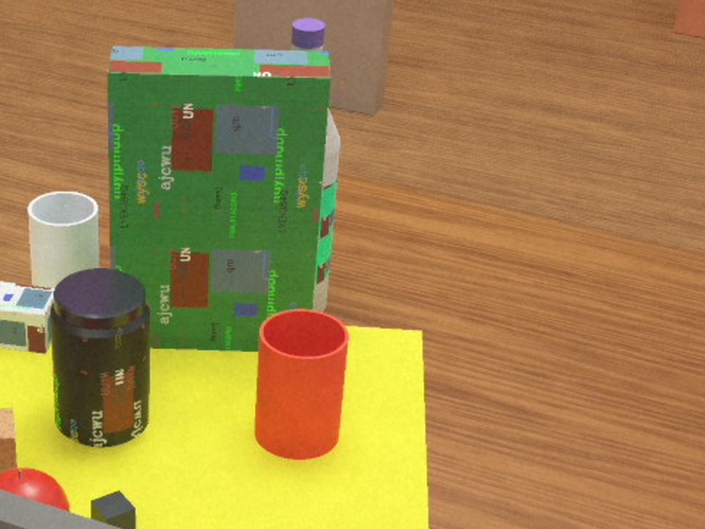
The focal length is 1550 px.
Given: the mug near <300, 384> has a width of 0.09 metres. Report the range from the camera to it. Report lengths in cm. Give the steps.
True span = 9.0 cm (as stated)
Edge pixels: (257, 380), (343, 388)
Span in the image = sqrt((343 - 257)^2 + (388 - 380)^2) = 86 px
Depth = focal length * true span / span in the image = 1550 * 9.0 / 86 = 162.2 cm
